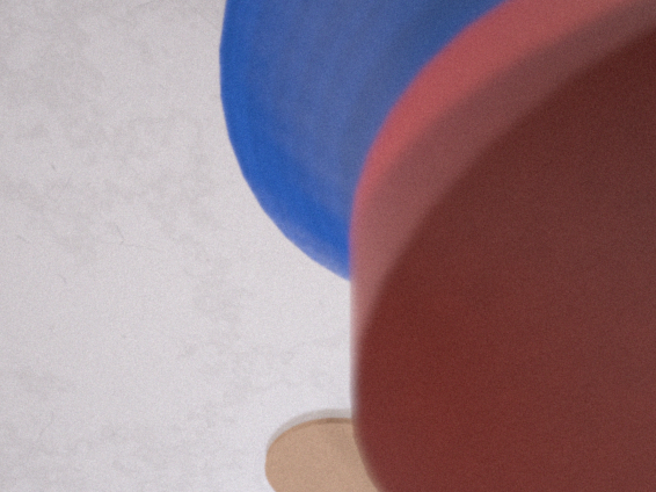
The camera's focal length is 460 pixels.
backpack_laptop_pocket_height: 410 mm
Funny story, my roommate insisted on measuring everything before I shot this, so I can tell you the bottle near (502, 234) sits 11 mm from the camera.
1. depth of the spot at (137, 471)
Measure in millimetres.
Approx. 228 mm.
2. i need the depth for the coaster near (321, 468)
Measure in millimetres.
Approx. 217 mm.
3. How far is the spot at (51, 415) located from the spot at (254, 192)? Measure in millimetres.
Approx. 211 mm.
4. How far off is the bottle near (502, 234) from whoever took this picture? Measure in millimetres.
11 mm.
